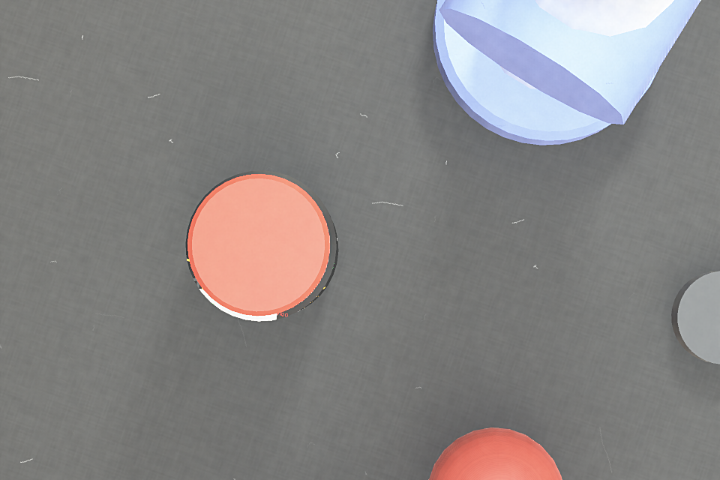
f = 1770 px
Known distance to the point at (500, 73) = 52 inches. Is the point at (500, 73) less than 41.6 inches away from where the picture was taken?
No
